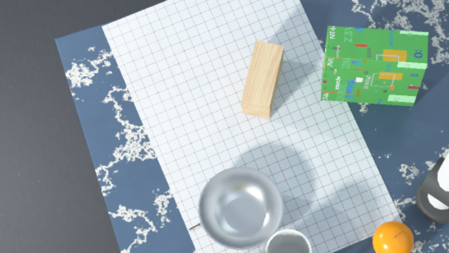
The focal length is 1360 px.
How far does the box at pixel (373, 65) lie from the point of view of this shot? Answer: around 2.19 m
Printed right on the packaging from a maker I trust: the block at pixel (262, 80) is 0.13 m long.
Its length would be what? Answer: 0.13 m
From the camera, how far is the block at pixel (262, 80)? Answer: around 2.38 m
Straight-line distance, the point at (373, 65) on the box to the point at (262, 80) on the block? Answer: around 0.22 m
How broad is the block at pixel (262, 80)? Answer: around 0.05 m
